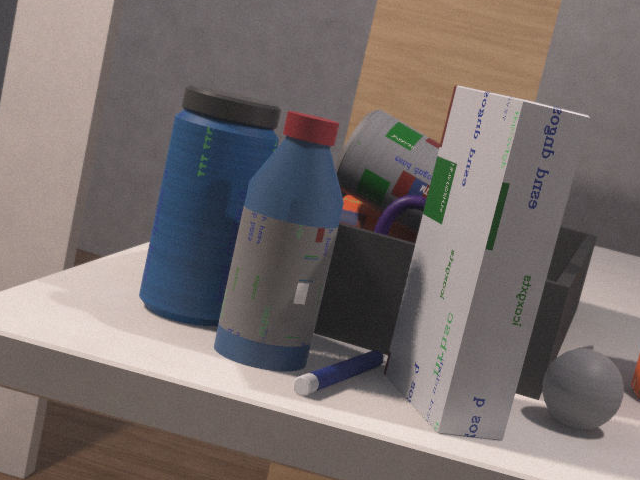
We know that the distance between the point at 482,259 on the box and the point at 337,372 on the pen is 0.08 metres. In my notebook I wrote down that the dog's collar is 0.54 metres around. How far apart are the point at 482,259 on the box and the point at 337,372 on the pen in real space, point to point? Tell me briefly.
According to the information above, 0.08 metres.
